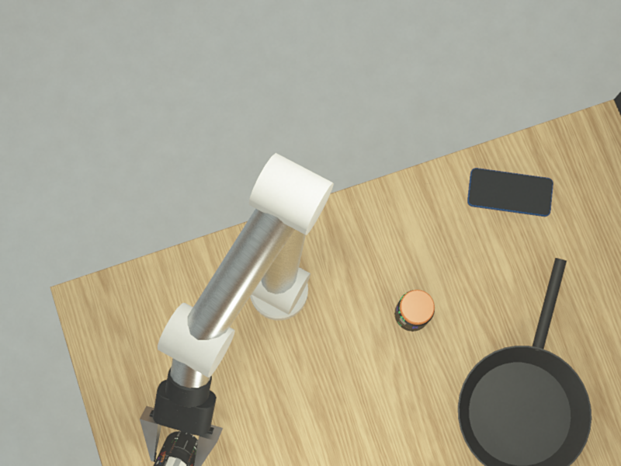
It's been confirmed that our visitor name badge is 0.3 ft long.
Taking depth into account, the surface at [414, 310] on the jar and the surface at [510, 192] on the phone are 1.1 ft apart.
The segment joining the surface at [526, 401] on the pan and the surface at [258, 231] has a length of 2.3 ft.
